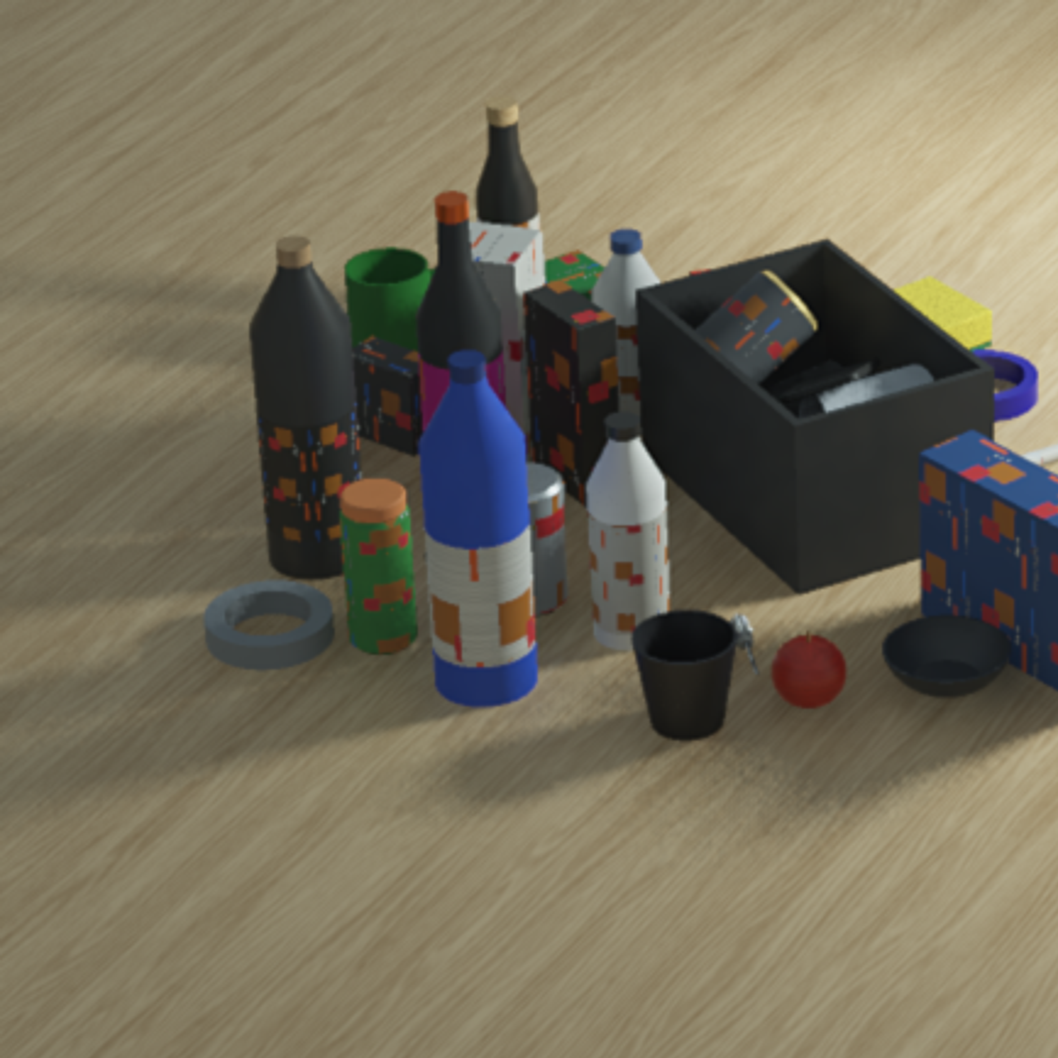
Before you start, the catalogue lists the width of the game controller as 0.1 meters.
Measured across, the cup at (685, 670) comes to 0.07 meters.
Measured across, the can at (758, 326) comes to 0.08 meters.
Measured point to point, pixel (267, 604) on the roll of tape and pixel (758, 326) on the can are 0.51 meters apart.
